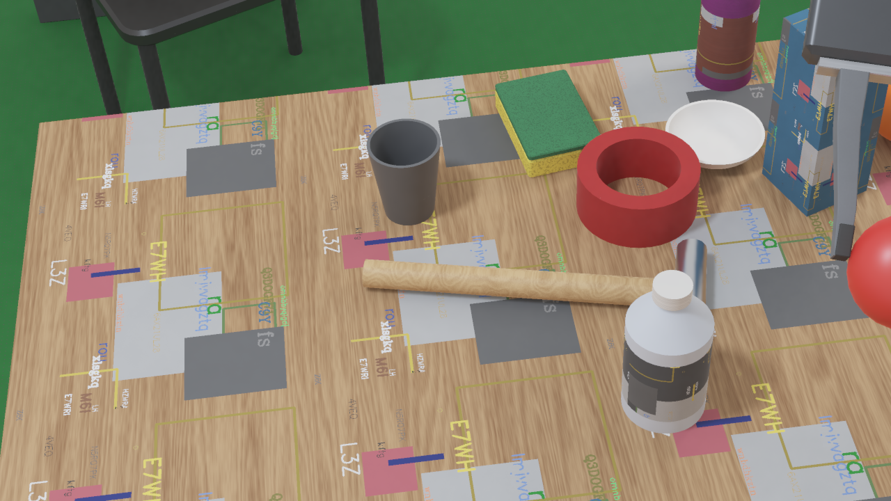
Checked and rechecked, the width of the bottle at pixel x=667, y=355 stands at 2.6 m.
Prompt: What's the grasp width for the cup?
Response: Approx. 2.2 inches

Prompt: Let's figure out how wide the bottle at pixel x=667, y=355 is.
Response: 2.6 m can't be right. It looks like about 2.6 inches.

